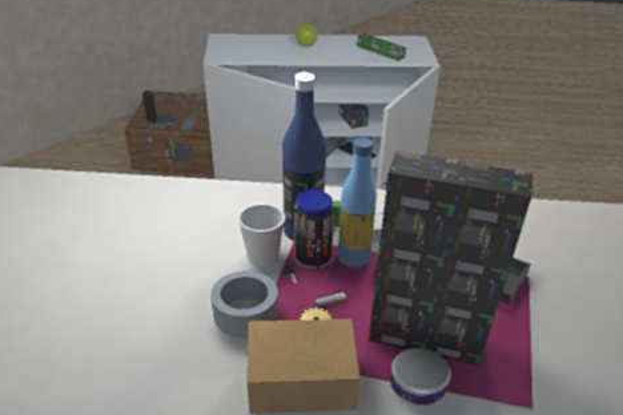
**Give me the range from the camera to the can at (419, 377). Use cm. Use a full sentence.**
The can at (419, 377) sits 88.4 cm from the camera.

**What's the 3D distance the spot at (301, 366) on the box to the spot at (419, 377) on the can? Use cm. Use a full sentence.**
In the real scene, the spot at (301, 366) on the box and the spot at (419, 377) on the can are separated by 17.2 cm, point to point.

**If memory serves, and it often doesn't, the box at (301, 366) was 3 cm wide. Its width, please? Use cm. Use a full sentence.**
The width across the box at (301, 366) works out to 14.9 cm.

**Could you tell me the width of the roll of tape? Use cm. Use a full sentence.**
Edge to edge, the roll of tape spans 10 cm.

